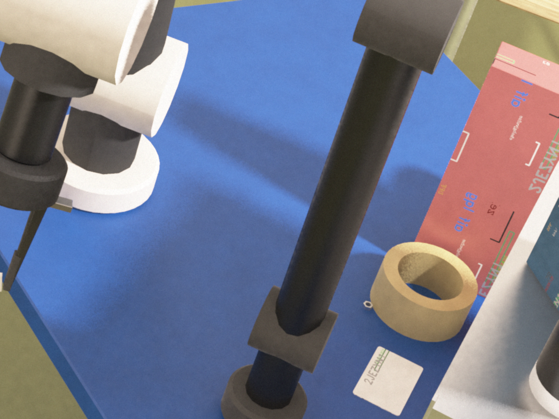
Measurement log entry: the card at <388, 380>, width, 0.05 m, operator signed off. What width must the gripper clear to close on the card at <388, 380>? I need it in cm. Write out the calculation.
Actual size = 5.0 cm, as given
No estimate is needed, so the answer is 5.0 cm.
